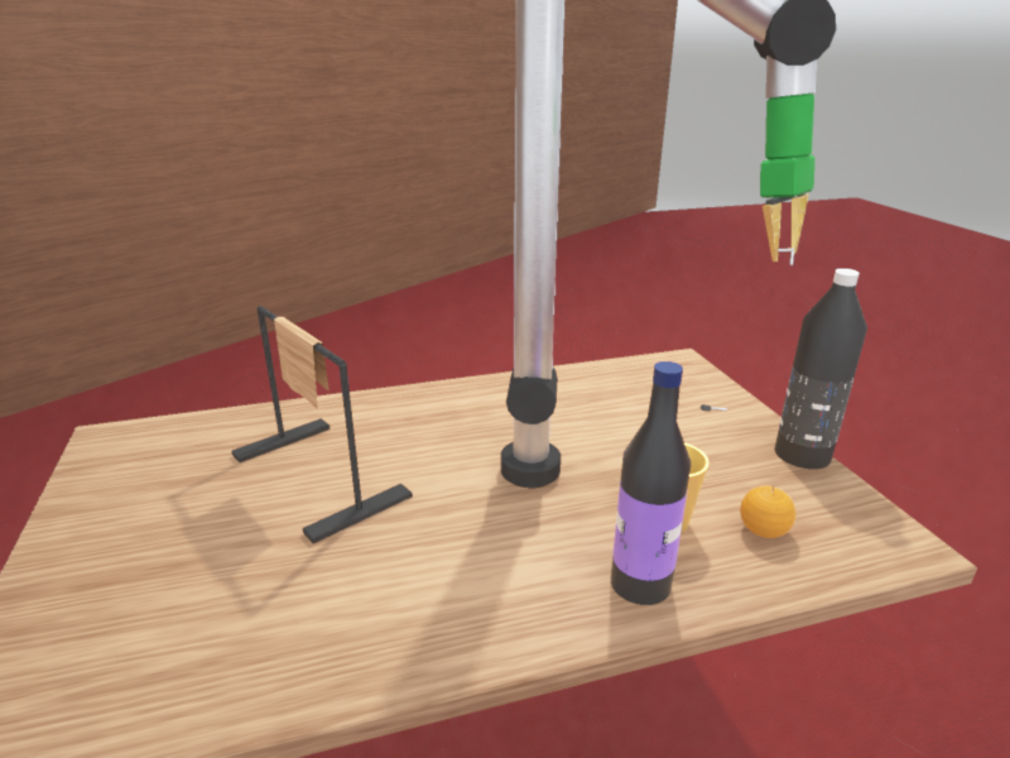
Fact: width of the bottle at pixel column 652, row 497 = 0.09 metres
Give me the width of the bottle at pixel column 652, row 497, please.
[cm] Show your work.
Actual span = 9.0 cm (given)
Answer: 9.0 cm
